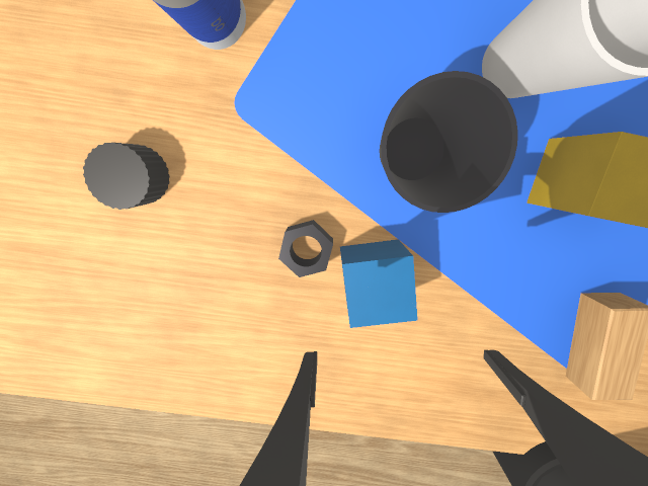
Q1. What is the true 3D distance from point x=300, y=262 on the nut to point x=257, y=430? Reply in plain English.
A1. Going straight from point x=300, y=262 on the nut to point x=257, y=430 covers 1.048 m.

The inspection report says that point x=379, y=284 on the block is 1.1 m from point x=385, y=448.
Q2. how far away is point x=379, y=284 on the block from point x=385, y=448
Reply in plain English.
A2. Point x=379, y=284 on the block and point x=385, y=448 are 1.1 m apart.

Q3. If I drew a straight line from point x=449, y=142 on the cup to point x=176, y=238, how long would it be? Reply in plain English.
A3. Measured point to point, point x=449, y=142 on the cup and point x=176, y=238 are 0.227 m apart.

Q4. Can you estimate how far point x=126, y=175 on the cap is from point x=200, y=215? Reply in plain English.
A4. Taking depth into account, point x=126, y=175 on the cap and point x=200, y=215 are 0.059 m apart.

